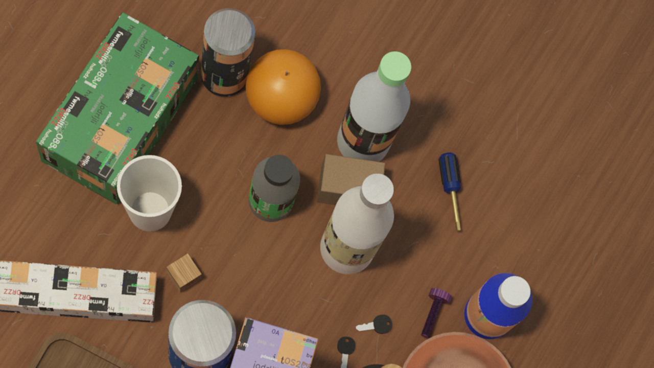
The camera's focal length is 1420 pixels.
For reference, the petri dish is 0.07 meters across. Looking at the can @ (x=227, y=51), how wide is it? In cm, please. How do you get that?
Distance from the camera ≈ 148.5 cm
Endpoints: (202, 50), (251, 54)
Apparent size = √((251 − 202)² + (54 − 50)²) = 49 px
Real size = distance from the camera × apparent size / focal length = 148.5 × 49 / 1420 = 5.1 cm
